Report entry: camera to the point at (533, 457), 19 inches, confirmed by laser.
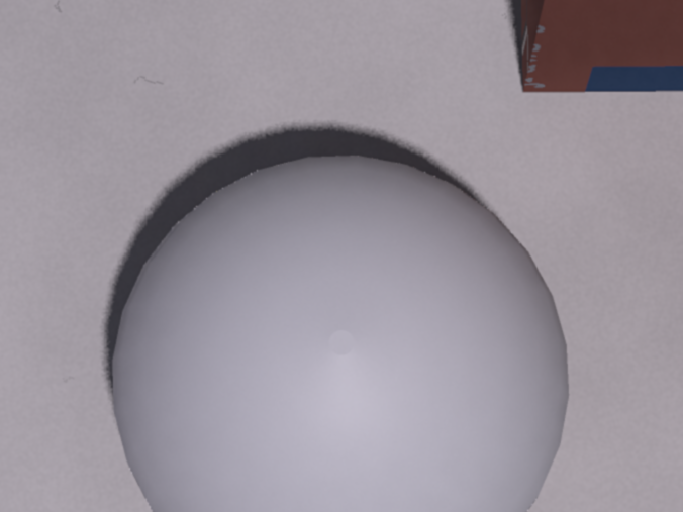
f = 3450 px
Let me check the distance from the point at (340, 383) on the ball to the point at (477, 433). 0.8 inches
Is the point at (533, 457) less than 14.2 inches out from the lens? No
